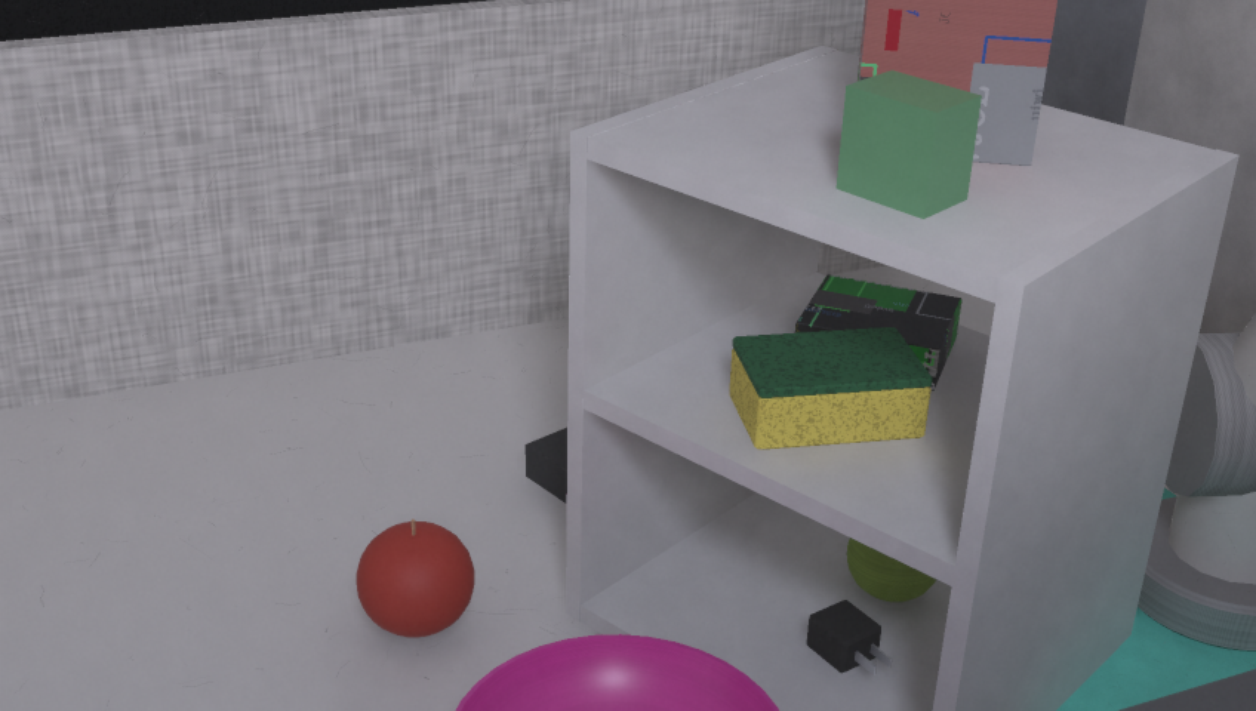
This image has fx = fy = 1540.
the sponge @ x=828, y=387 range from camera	84.2 centimeters
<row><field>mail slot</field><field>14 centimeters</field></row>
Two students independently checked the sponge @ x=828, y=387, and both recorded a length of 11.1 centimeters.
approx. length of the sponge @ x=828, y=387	11.1 centimeters
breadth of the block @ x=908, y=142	6.1 centimeters
